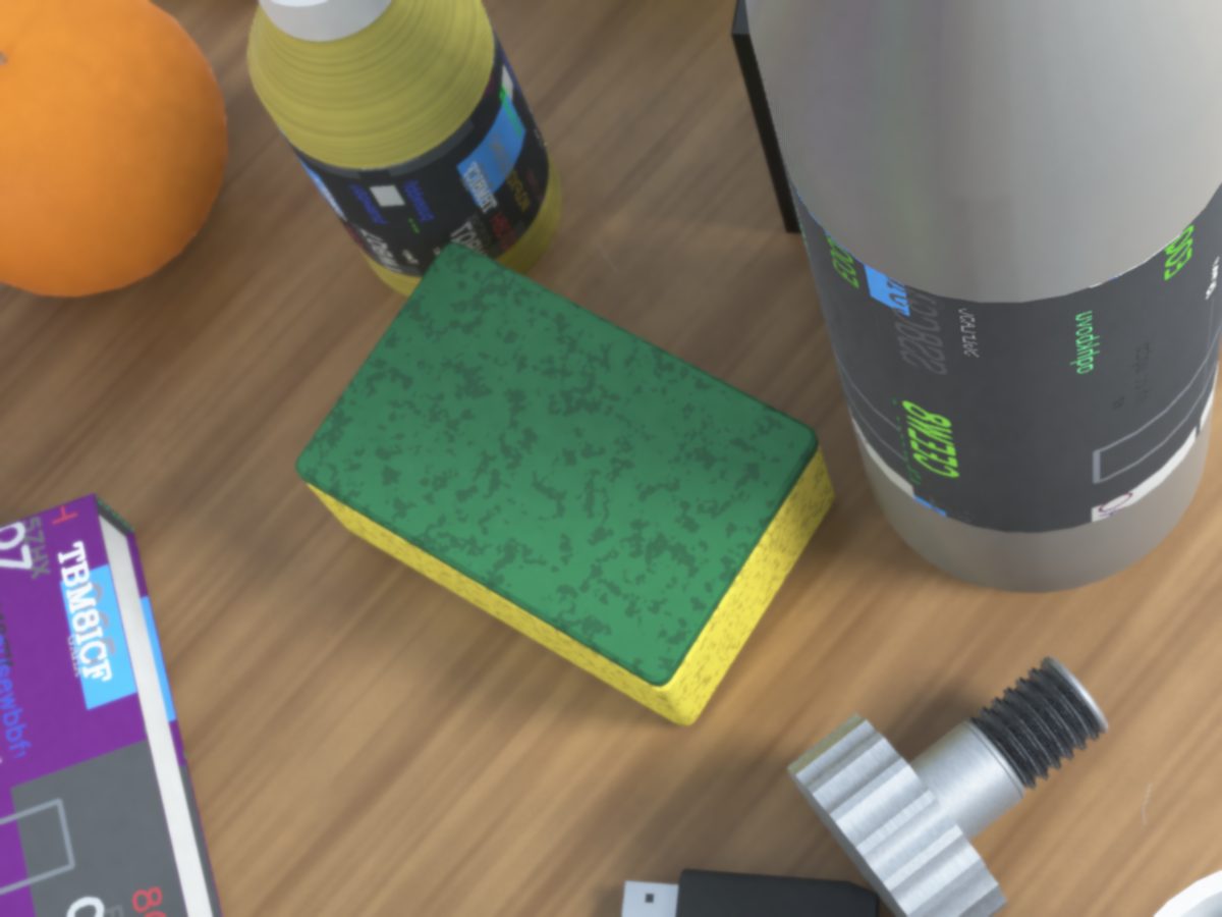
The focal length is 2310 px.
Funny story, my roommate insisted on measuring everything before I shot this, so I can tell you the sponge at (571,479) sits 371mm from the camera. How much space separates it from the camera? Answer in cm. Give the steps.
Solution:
Depth = 37.1 cm, as given
Answer: 37.1 cm
